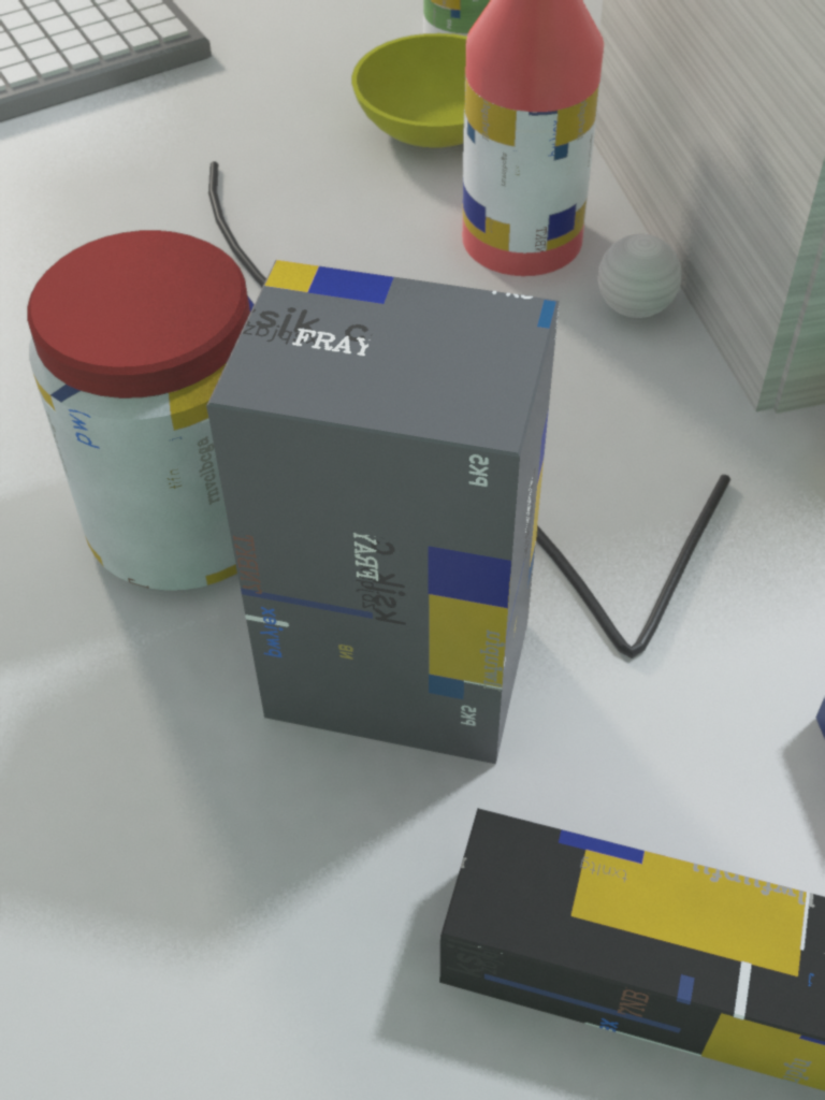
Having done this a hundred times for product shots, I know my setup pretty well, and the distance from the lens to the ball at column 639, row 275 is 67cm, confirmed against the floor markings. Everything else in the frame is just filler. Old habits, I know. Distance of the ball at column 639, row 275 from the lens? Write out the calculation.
Distance ≈ 67.0 cm (from the question)
There's nothing to calculate: the depth is 67.0 cm.
